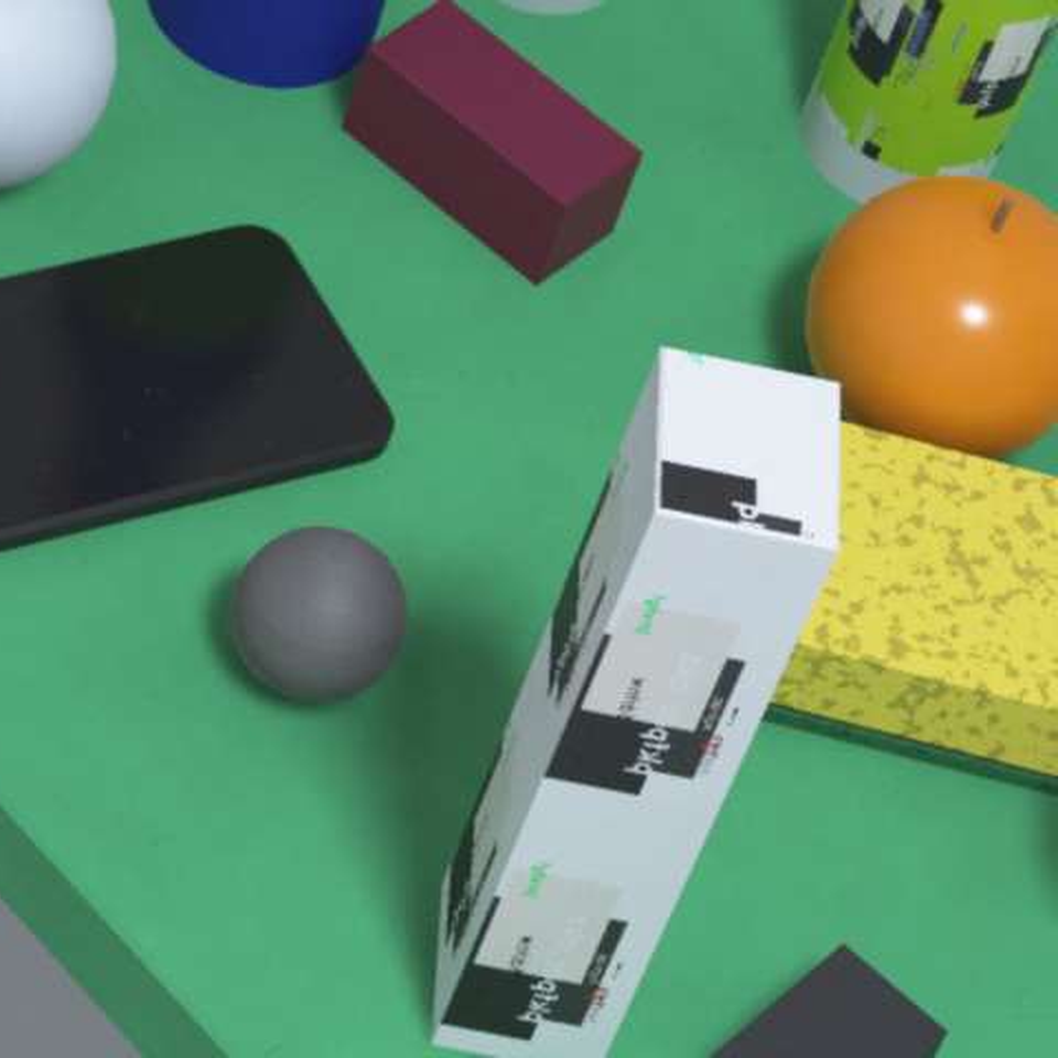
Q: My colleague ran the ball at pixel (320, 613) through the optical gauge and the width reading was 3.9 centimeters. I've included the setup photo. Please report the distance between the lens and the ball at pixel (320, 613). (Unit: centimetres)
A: That's 124.3 centimeters.
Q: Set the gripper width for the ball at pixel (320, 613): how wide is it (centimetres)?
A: 3.9 centimeters
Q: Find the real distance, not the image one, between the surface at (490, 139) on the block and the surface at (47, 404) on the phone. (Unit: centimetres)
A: It comes to 13.6 centimeters.
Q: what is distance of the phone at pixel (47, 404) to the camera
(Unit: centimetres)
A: It's 130.4 centimeters away.
